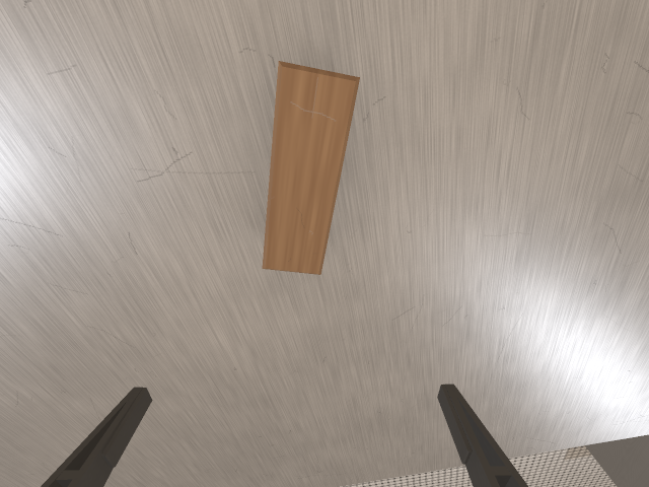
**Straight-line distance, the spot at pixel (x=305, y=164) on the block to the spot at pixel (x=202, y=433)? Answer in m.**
That's roughly 0.247 m.

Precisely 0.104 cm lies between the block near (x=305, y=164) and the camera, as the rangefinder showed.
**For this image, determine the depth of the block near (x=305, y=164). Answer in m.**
About 0.104 m, going by the photo. Is 0.104 cm a typo?

